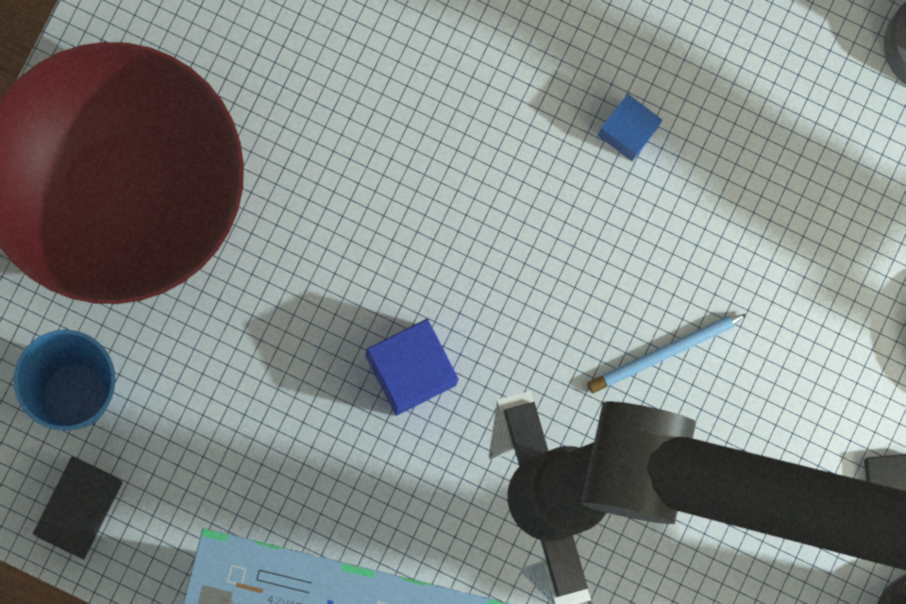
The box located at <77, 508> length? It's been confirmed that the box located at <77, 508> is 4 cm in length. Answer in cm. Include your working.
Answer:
Physical span ≈ 4.0 cm, as given
Answer: 4.0 cm
